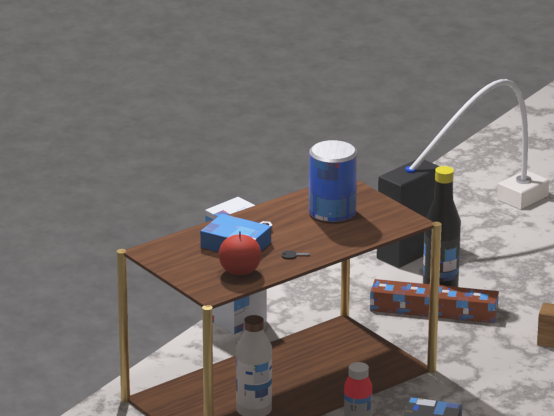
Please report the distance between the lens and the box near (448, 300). approximately 4.24 meters
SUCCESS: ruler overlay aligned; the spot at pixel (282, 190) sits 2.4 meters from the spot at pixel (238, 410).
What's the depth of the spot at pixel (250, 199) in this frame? approximately 6.13 meters
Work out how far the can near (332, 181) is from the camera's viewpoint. approximately 3.78 meters
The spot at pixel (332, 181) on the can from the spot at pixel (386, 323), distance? approximately 0.37 meters
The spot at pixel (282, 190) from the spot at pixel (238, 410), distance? 2.4 meters
